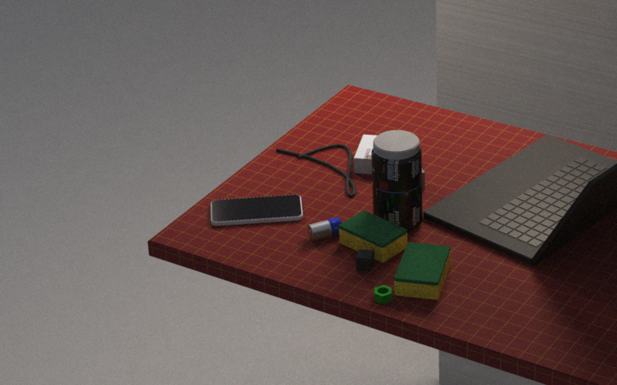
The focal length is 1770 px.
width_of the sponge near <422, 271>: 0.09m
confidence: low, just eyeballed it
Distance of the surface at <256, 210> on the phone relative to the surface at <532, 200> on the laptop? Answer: about 0.44m
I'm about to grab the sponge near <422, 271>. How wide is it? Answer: about 0.07m
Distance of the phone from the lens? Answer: about 2.81m
